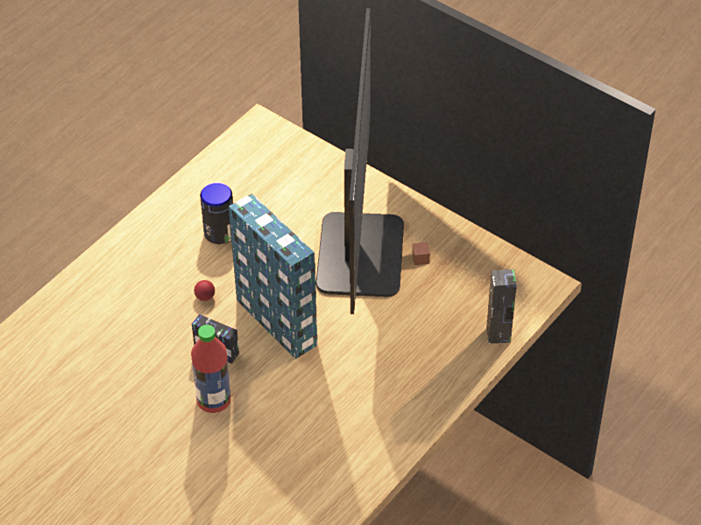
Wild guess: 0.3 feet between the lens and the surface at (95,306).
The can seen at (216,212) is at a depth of 11.7 feet.
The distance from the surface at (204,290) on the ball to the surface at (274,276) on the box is 0.8 feet.
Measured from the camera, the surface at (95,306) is 11.6 feet away.
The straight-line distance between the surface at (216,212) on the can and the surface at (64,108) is 5.7 feet.
